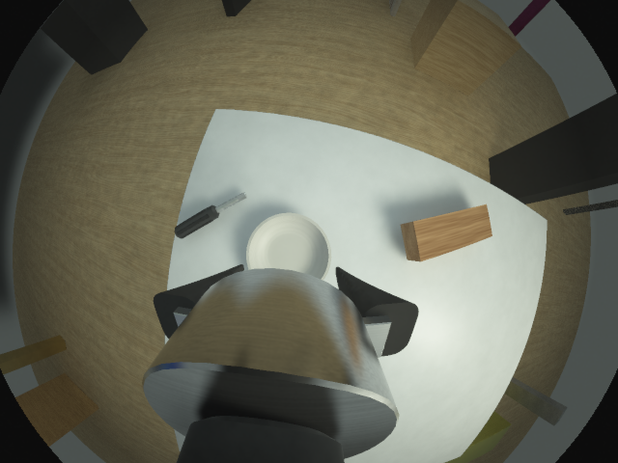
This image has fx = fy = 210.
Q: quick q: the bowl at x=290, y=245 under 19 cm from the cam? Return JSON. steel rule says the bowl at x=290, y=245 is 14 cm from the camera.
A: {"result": true}
